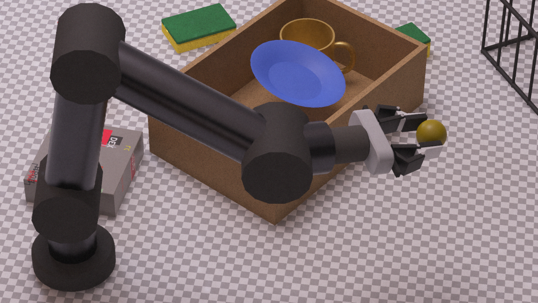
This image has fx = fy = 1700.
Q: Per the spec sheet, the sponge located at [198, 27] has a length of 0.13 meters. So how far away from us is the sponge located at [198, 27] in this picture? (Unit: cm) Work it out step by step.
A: Actual span = 13.0 cm (as stated)
Endpoints: (166, 37), (231, 18)
Apparent span = √((231 - 166)² + (37 - 18)²) = 68 px
Distance = focal length × actual span / apparent span = 1700 × 13.0 / 68 = 325.0 cm
